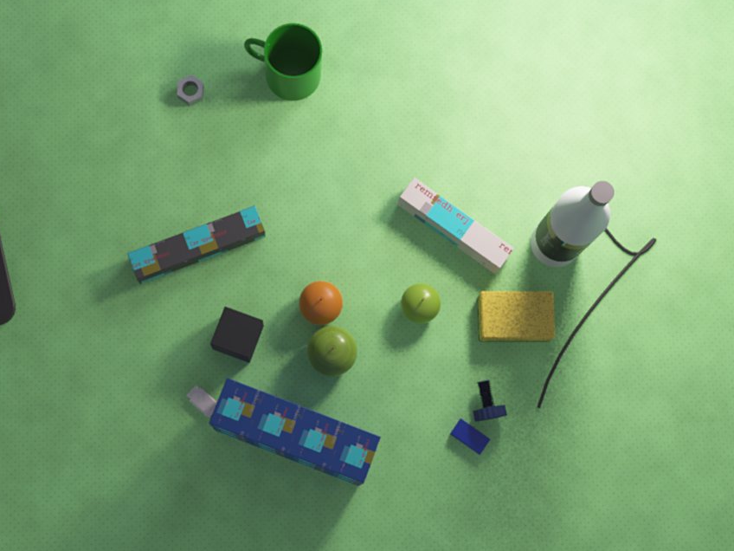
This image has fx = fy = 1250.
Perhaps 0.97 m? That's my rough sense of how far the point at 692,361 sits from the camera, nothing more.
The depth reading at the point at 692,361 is 1.89 m.
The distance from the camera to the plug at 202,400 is 1.83 m.
